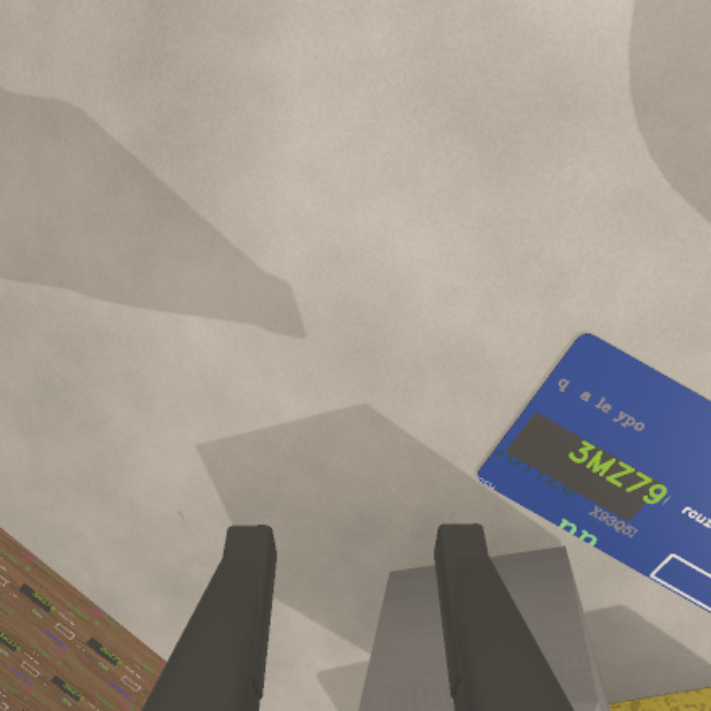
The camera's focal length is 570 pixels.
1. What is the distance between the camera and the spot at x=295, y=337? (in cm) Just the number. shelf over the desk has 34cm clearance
16.8
